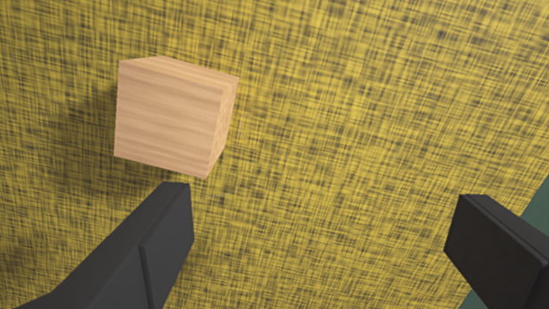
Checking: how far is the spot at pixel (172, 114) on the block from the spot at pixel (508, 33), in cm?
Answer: Approximately 17.8 centimetres
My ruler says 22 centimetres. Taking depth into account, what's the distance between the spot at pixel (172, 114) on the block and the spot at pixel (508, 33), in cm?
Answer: 22 centimetres
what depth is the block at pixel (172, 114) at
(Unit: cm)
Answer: Approximately 15.8 centimetres
